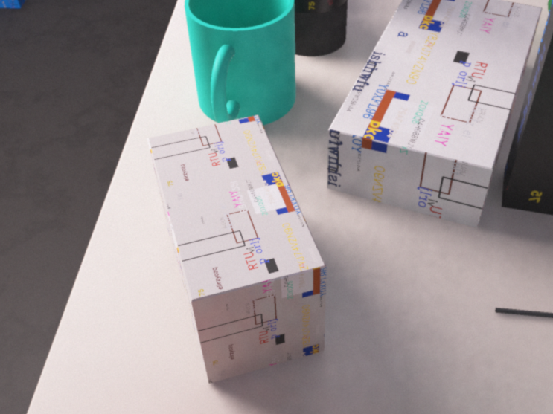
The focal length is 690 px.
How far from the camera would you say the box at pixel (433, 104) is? 45.1cm
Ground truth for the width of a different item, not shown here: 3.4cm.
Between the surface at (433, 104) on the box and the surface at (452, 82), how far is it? 2.8cm
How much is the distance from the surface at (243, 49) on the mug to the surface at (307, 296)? 20.4cm
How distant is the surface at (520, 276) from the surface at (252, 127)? 18.5cm
